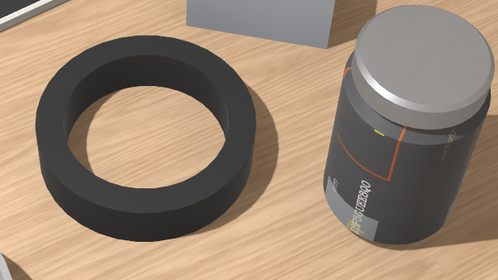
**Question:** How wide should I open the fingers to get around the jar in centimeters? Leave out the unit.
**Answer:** 5.9

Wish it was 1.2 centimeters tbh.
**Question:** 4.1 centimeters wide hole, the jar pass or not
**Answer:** No.

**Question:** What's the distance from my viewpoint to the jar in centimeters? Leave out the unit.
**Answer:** 44.9

